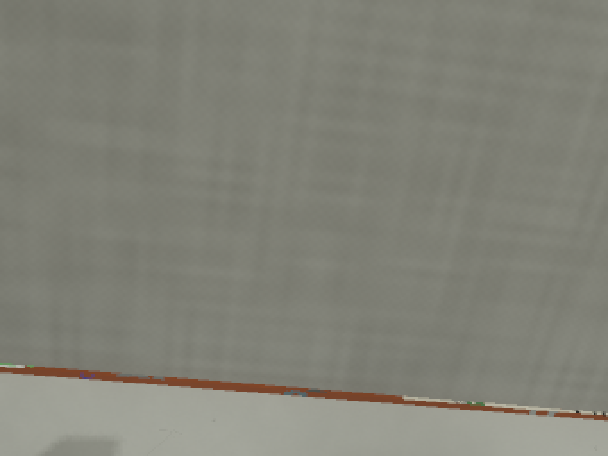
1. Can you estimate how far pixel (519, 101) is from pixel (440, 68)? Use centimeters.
around 1.6 centimetres
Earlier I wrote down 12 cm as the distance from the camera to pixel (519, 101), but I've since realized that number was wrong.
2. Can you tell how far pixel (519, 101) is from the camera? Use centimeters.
around 12.5 centimetres
